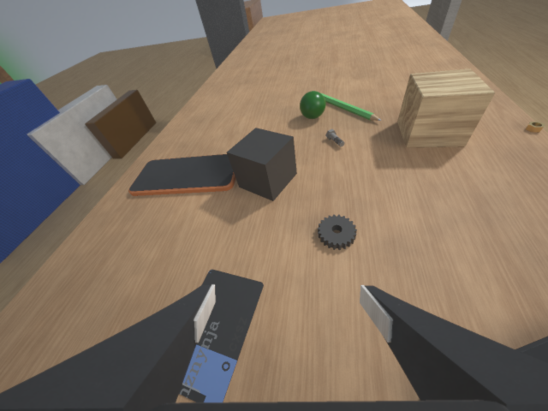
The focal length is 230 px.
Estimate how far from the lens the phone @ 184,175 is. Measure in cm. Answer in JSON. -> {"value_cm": 29.8}
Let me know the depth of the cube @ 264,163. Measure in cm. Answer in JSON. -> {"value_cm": 21.9}
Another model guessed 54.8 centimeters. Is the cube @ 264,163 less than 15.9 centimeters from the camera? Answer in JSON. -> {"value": false}
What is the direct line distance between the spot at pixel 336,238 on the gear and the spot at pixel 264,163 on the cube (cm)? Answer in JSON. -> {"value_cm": 9.7}
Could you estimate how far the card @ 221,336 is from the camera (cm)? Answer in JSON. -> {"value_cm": 17}
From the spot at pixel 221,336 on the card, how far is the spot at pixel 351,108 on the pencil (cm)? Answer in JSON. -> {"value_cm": 34.5}
